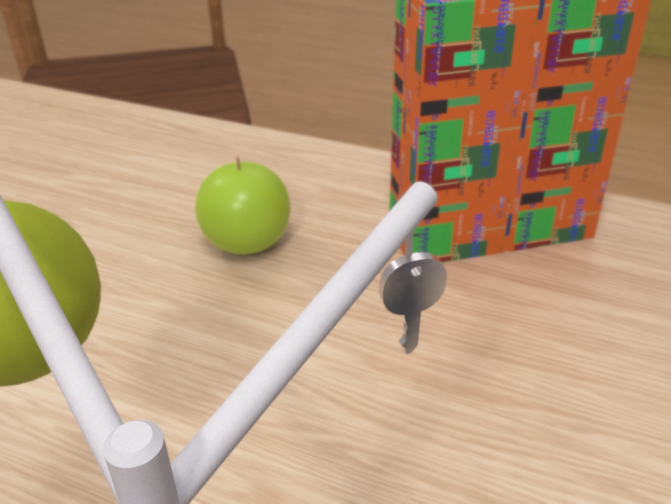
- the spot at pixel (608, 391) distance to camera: 17.6 in.
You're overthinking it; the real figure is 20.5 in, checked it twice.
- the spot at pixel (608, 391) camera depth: 20.5 in.
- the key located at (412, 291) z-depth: 10.8 in.
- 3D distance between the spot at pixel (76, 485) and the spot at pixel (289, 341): 12.5 in.
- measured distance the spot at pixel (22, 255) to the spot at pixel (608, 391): 16.8 in.
